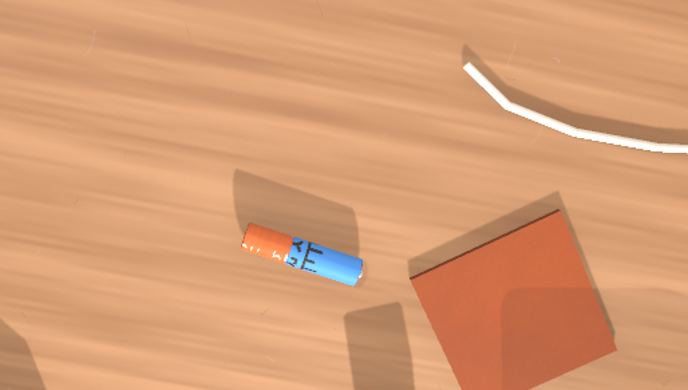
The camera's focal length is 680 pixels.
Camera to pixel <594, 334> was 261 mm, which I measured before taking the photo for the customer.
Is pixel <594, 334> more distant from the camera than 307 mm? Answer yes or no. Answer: no
